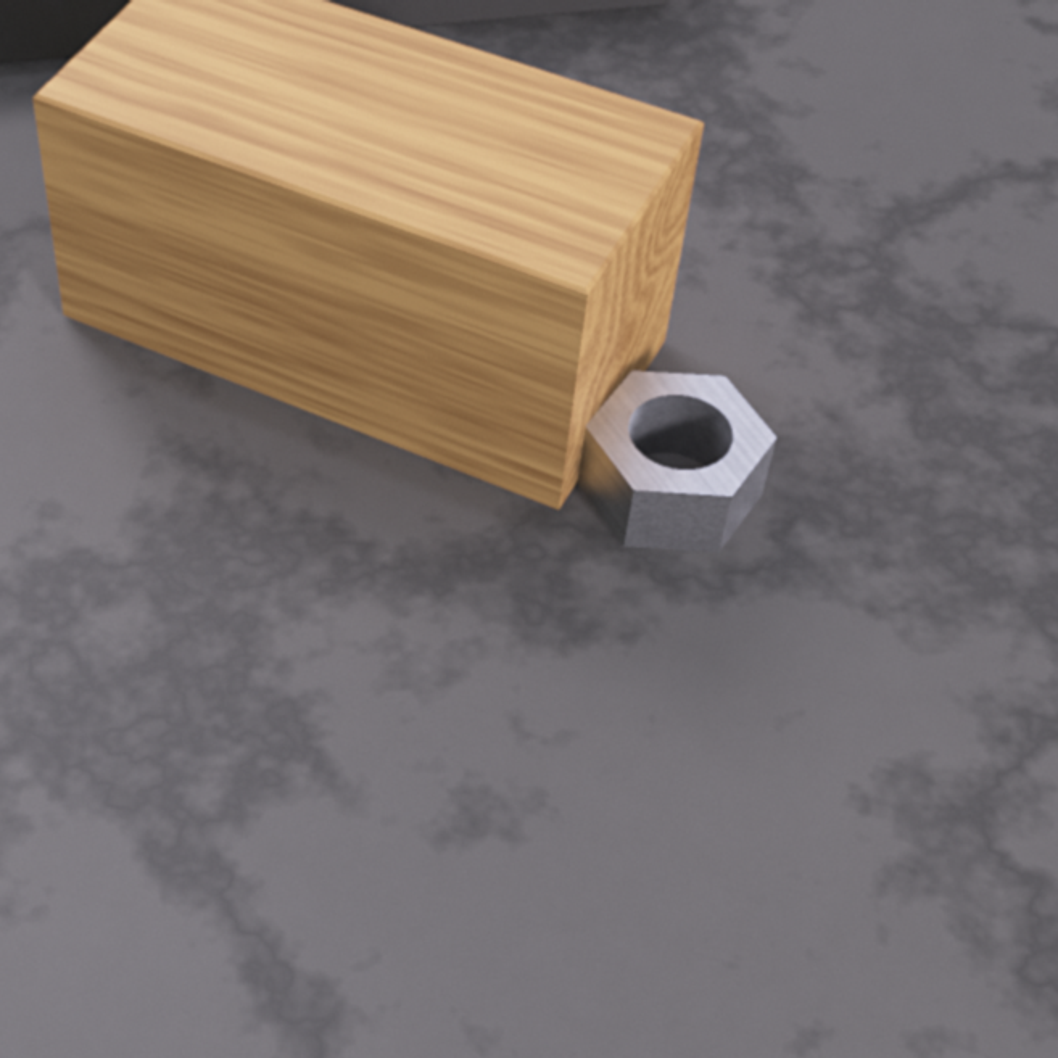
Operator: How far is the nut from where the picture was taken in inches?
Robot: Somewhere near 12.6 inches.
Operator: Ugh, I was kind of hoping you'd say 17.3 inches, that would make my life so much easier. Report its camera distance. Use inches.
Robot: Its depth is about 12.6 inches.
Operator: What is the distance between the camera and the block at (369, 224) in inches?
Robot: Estimated at 11.5 inches.
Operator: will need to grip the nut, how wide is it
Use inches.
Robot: It's about 1.1 inches across.
